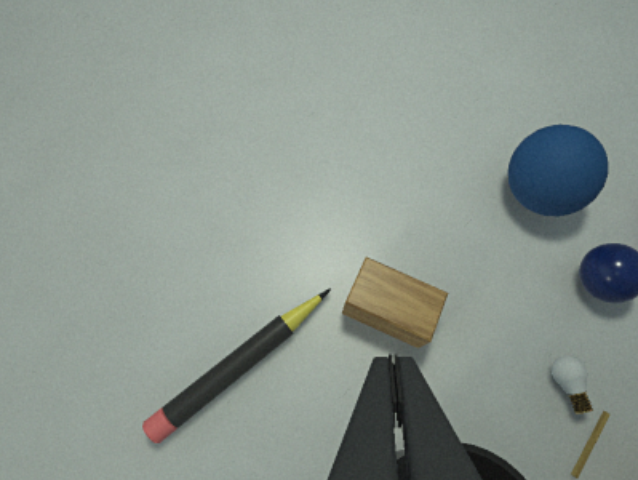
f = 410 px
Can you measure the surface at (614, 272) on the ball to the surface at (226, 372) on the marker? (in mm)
260

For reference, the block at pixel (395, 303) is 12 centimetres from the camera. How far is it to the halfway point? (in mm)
60

